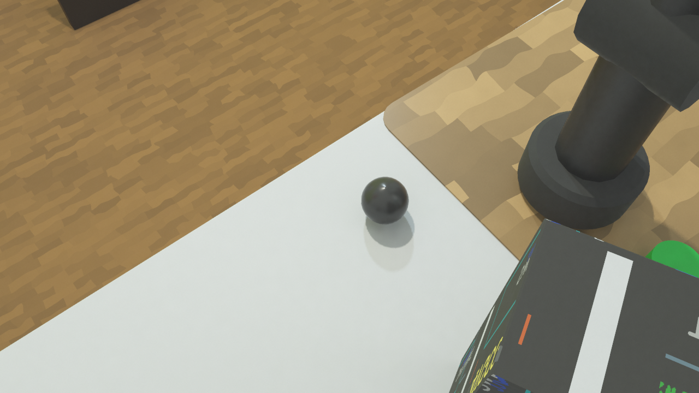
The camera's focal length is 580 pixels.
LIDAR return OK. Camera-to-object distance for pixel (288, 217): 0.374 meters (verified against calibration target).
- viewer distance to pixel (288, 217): 0.374 meters
